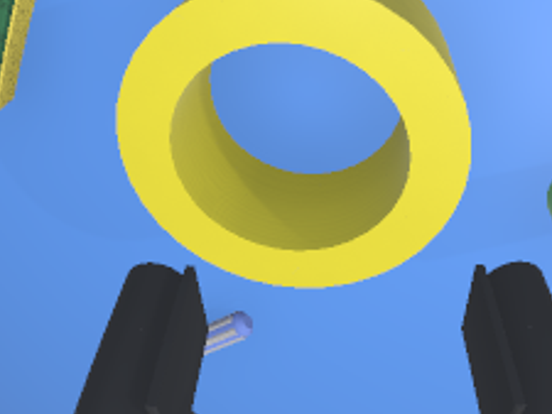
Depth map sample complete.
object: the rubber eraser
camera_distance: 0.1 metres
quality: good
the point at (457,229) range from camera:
0.23 metres
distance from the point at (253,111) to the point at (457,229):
0.1 metres
